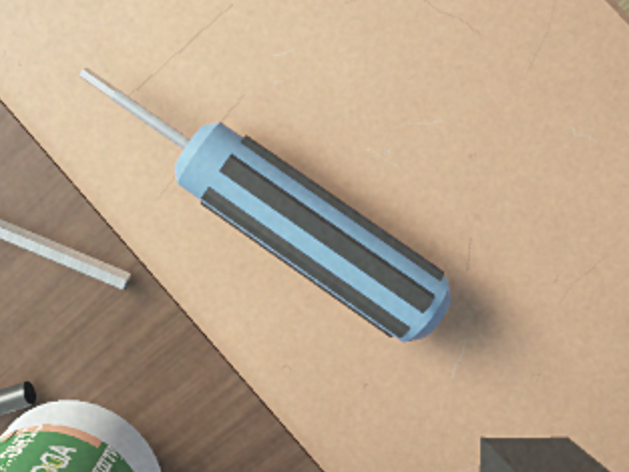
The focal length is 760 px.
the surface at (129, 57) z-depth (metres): 0.19
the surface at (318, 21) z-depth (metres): 0.19
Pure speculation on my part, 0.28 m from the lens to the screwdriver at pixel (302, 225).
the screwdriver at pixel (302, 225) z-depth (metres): 0.18
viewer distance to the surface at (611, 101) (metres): 0.19
